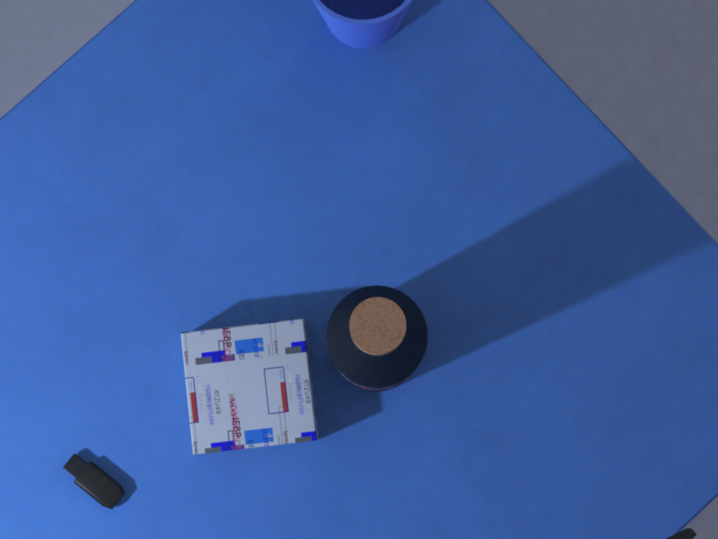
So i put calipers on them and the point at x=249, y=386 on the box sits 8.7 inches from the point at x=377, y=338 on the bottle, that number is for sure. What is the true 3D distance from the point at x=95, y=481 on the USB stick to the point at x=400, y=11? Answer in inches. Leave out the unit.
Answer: 14.7
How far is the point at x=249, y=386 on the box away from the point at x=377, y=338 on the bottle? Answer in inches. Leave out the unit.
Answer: 8.7
